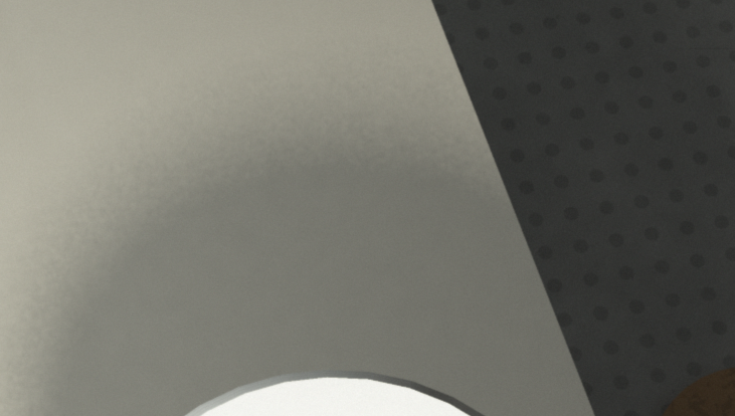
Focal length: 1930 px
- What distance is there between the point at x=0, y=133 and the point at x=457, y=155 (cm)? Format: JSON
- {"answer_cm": 9.4}
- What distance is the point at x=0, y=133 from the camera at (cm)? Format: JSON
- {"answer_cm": 39.4}
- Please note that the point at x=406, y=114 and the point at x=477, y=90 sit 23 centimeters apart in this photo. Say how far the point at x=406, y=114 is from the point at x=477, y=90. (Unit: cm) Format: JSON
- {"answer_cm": 23}
